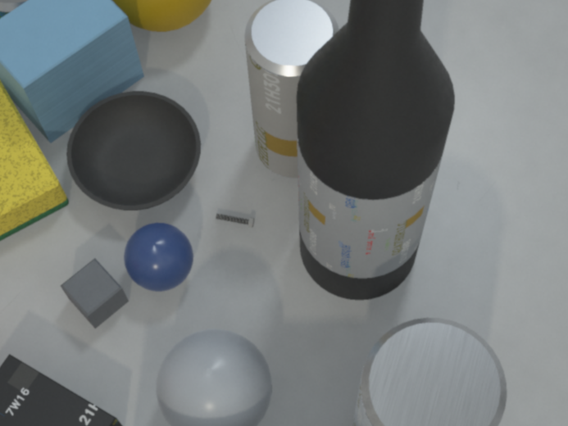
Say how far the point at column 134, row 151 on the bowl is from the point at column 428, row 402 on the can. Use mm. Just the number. 285
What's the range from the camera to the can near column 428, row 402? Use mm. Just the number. 504
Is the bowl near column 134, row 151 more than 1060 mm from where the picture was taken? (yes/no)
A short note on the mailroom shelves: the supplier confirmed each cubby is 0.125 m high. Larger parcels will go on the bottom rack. No
